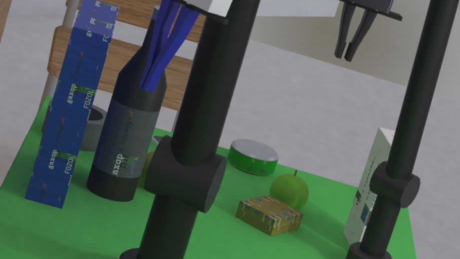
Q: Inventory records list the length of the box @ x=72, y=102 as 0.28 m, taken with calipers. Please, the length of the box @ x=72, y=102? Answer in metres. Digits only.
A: 0.28
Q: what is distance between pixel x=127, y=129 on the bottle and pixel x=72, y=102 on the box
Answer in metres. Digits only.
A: 0.12
